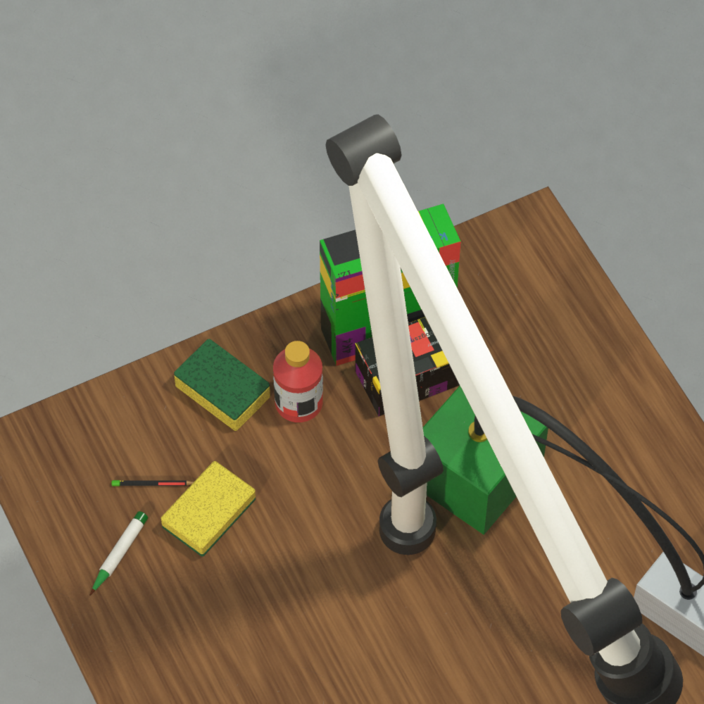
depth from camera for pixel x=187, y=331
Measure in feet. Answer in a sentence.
The depth is 13.3 ft.
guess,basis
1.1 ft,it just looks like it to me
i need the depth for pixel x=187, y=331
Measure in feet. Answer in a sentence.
It's 13.3 ft away.
